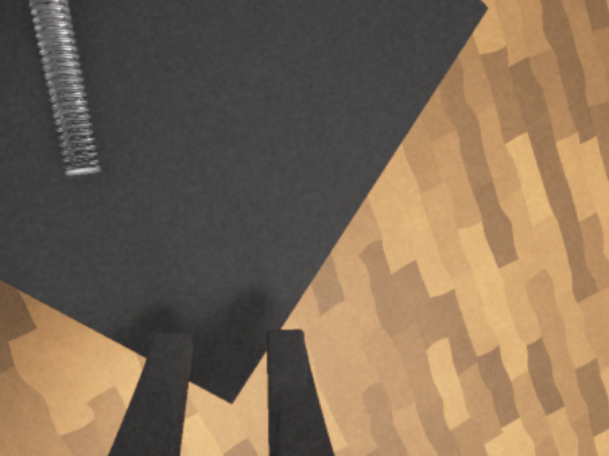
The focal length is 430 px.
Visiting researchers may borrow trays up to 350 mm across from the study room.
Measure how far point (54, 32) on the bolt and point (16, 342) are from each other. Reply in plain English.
The distance is about 130 mm.

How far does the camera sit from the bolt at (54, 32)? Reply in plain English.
It's 87 mm away.

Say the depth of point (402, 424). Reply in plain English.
It's about 223 mm away.

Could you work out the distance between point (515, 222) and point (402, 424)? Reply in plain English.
I get 121 mm.

